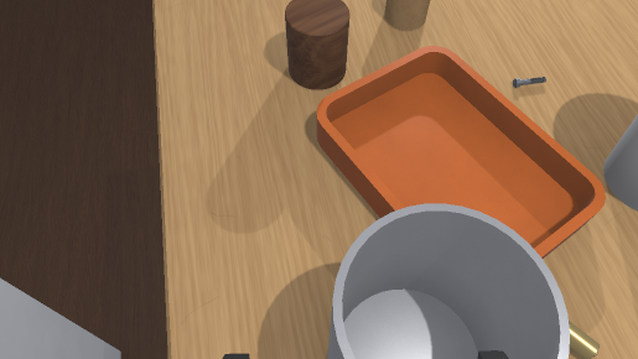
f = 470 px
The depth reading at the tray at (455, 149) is 29cm.
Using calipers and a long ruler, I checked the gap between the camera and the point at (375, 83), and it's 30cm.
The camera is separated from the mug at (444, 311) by 24cm.
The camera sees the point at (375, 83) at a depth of 30cm.
